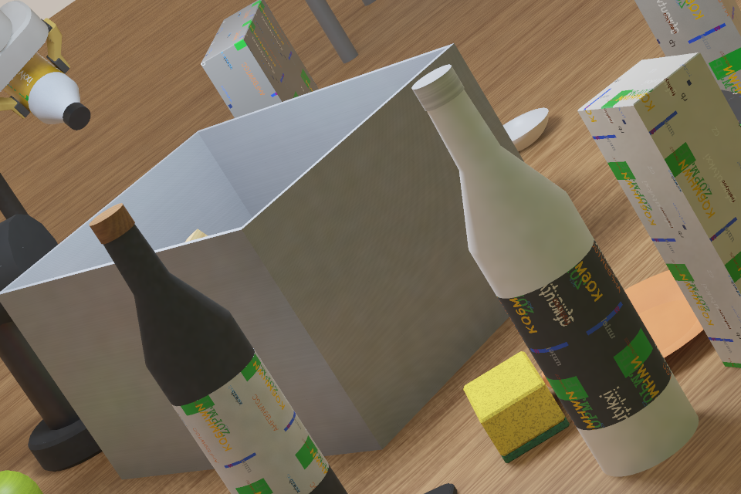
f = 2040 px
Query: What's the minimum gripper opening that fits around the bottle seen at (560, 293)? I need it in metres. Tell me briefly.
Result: Around 0.07 metres across.
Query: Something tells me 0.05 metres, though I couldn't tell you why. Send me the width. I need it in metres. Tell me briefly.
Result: Around 0.07 metres across.
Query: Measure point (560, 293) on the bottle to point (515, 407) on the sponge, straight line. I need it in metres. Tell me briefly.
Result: Just about 0.19 metres.
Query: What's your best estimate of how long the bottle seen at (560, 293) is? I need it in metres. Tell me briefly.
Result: 0.31 metres end to end.
